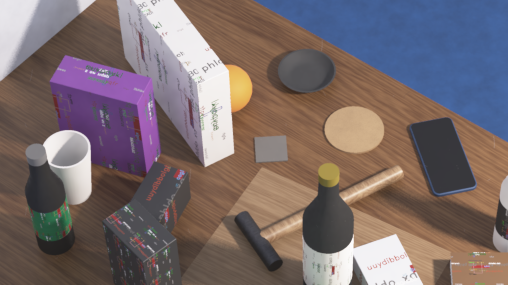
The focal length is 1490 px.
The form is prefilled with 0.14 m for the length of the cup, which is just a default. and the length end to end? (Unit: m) roughly 0.13 m
